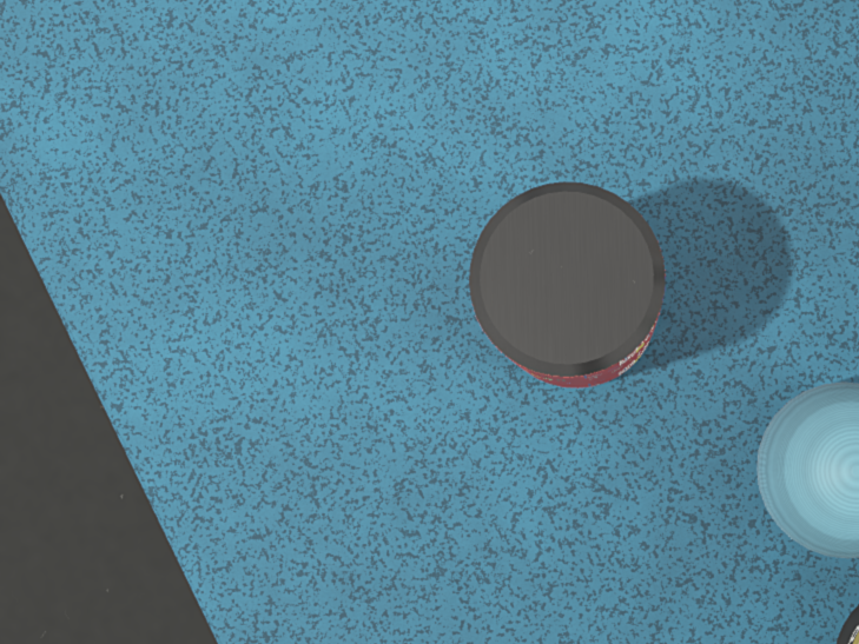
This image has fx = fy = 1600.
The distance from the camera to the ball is 57.8 centimetres.
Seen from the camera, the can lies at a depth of 53.1 centimetres.
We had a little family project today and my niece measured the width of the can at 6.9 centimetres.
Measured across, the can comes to 6.9 centimetres.
